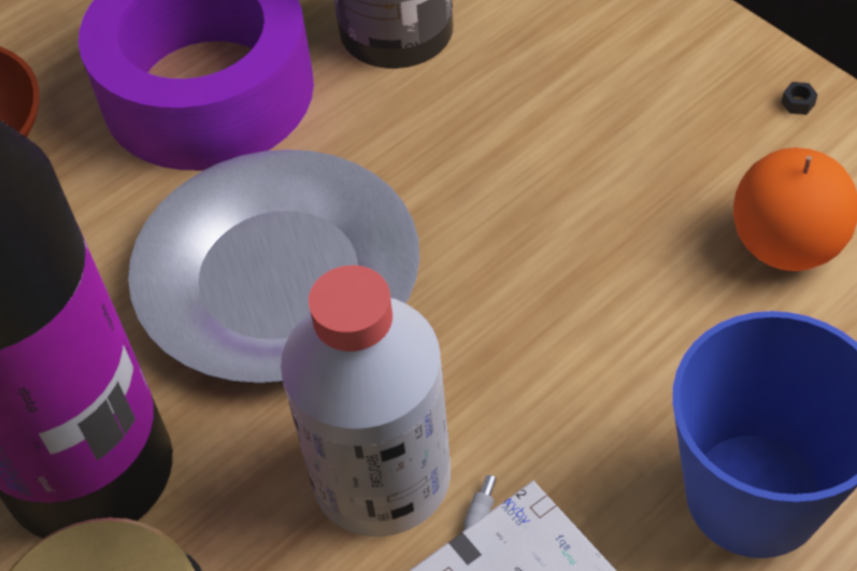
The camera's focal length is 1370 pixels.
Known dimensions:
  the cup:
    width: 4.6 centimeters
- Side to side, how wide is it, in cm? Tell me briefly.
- Width-wise, the cup comes in at 4.6 centimeters.
